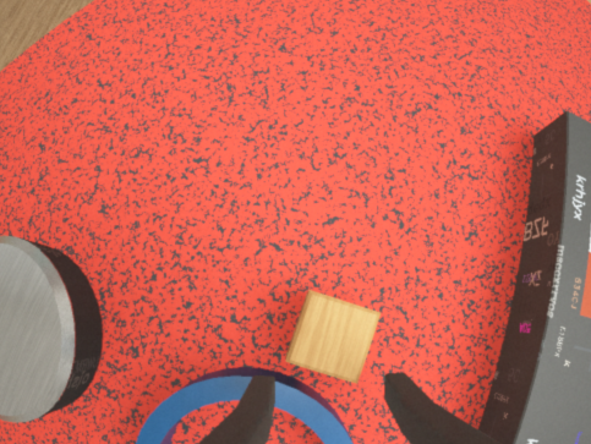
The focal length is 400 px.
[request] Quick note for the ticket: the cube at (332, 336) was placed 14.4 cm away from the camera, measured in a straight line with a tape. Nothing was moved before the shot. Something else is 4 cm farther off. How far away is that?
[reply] 18.4 cm
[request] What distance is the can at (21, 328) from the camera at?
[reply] 13.6 cm
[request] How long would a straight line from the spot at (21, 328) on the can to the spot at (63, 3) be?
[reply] 164 cm
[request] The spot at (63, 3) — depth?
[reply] 123.6 cm
